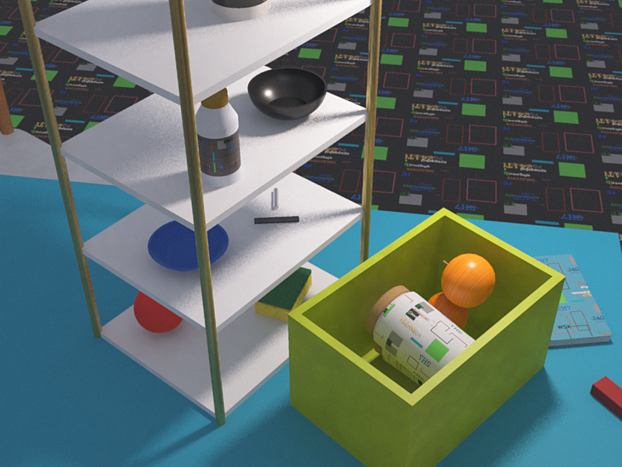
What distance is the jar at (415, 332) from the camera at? 110 cm.
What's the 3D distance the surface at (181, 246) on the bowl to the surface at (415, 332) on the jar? 32.8 cm.
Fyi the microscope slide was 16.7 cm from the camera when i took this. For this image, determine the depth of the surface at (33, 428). 116.9 cm.
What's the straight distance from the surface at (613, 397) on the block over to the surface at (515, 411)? 12.9 cm.
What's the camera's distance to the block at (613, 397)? 118 cm.
